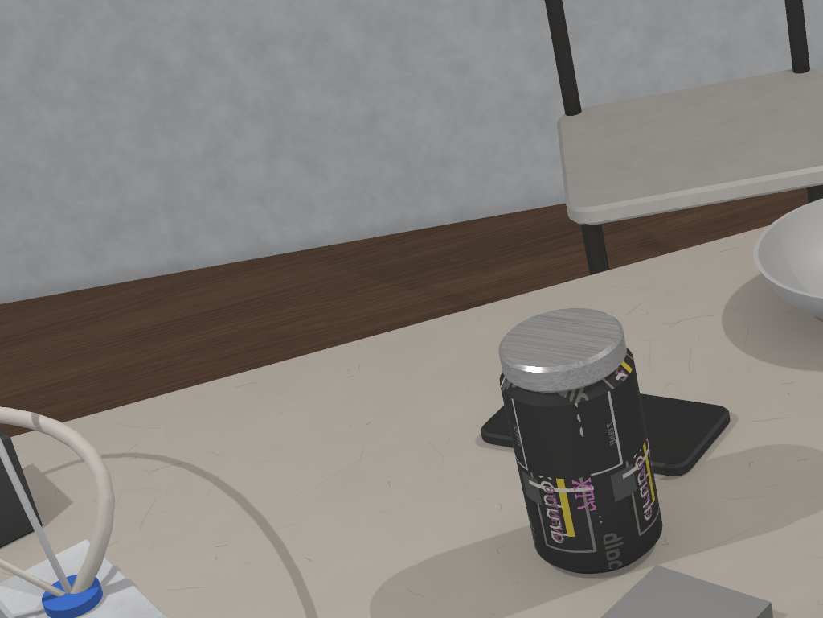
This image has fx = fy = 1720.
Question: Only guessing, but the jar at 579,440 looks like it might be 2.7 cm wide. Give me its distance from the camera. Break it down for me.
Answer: True size ≈ 6.9 cm
Endpoints: (515, 454), (645, 428)
Size in pixels = √((645 − 515)² + (454 − 428)²) = 133 px
Distance = focal length × true size ÷ size in pixels = 1720 × 6.9 ÷ 133 = 89.2 cm
